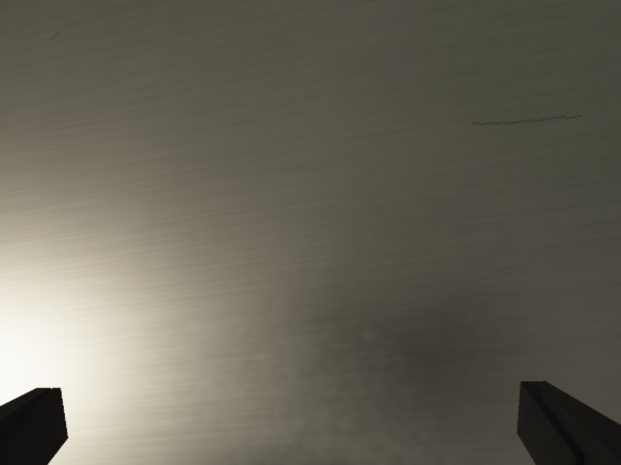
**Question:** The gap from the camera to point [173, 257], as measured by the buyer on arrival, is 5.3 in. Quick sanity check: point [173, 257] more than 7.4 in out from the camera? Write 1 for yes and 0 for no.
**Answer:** 0

